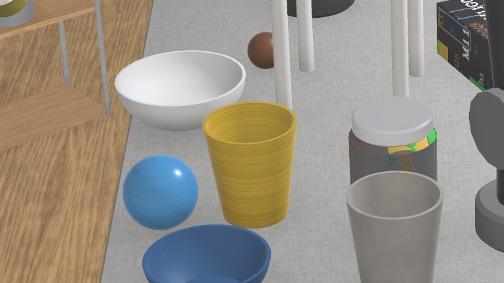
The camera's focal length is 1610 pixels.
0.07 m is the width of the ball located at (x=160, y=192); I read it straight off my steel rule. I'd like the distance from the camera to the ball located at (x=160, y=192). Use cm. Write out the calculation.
True size: about 7.0 cm (your figure)
Edge pixels: (126, 175), (193, 209)
Apparent size = sqrt((193 - 126)^2 + (209 - 175)^2) = 75 px
Distance from the camera = focal length * true size / apparent size = 1610 * 7.0 / 75 = 150.3 cm
